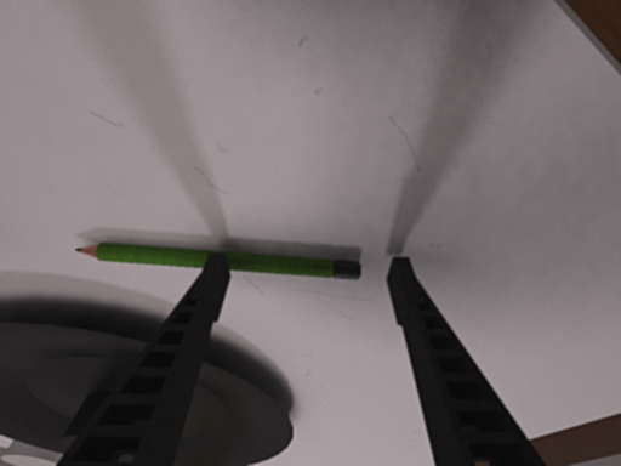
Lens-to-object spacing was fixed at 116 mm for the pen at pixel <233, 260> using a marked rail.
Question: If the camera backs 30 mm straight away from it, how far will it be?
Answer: 146 mm.

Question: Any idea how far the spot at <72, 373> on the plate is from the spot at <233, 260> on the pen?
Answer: About 167 mm.

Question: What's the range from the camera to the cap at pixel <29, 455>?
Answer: About 266 mm.

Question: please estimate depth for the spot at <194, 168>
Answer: About 98 mm.

